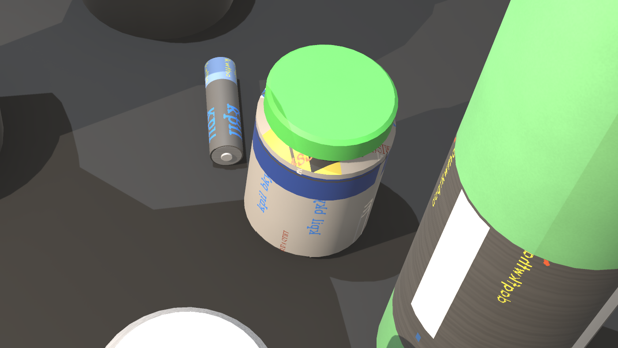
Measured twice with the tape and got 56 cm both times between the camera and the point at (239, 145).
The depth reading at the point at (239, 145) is 56 cm.
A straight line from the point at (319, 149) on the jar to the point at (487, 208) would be 12 cm long.
